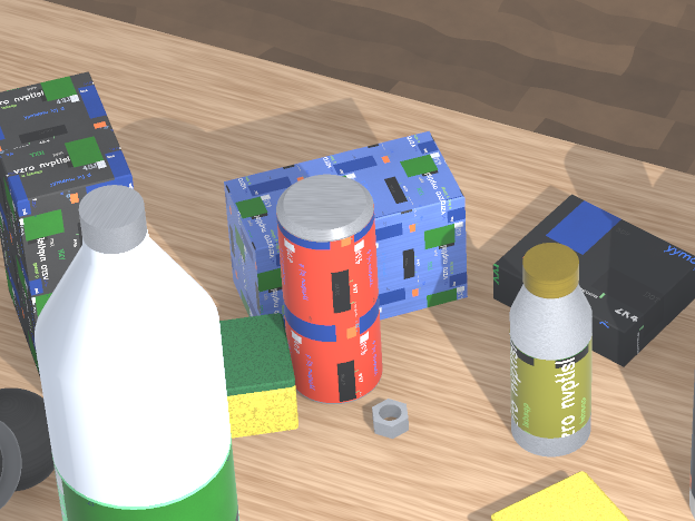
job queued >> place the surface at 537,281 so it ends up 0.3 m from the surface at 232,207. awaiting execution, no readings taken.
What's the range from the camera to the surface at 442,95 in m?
3.4
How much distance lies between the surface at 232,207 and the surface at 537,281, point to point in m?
0.2
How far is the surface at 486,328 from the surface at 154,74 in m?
0.3
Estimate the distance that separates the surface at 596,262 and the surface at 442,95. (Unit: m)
1.6
